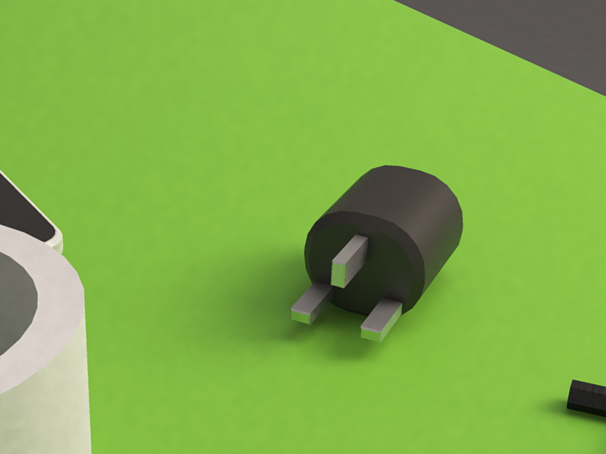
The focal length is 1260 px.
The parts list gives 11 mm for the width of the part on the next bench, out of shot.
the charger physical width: 38 mm
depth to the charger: 372 mm
